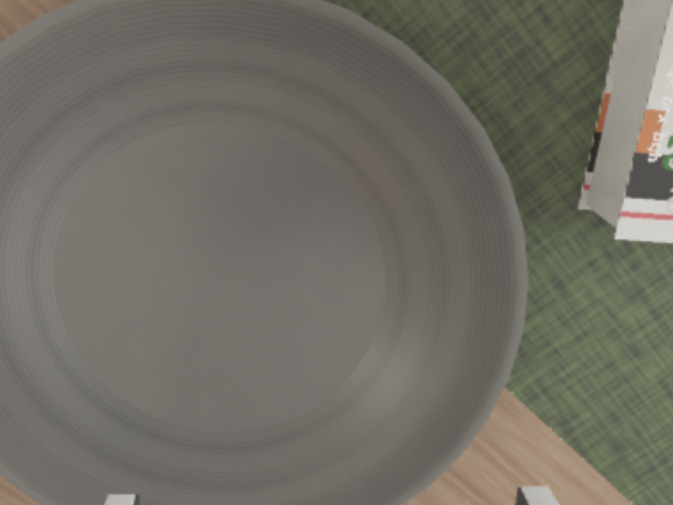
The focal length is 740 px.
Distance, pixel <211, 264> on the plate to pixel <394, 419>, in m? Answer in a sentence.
Measured point to point, pixel <211, 264> on the plate and pixel <394, 419> are 0.08 m apart.
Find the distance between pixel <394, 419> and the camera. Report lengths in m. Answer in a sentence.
The scene depth at pixel <394, 419> is 0.24 m.
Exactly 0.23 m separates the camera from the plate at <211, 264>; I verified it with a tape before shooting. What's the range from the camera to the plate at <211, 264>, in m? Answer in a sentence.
The distance between the lens and the plate at <211, 264> is 0.23 m.
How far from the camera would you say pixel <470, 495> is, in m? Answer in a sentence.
The distance from the camera to pixel <470, 495> is 0.27 m.
